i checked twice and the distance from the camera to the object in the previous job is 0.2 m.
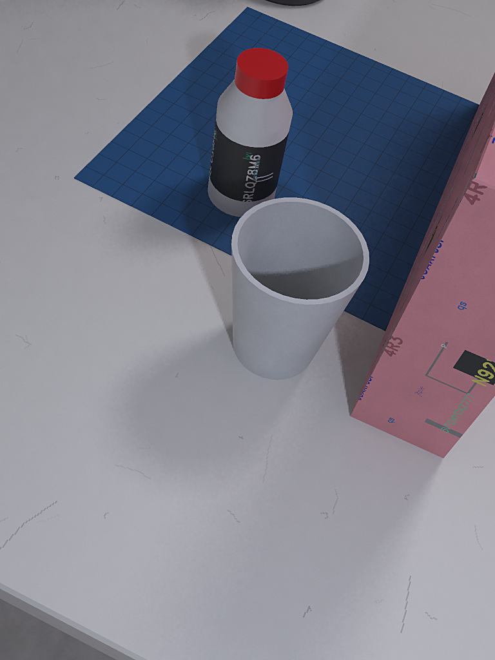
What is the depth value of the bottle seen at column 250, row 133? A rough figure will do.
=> About 0.44 m.
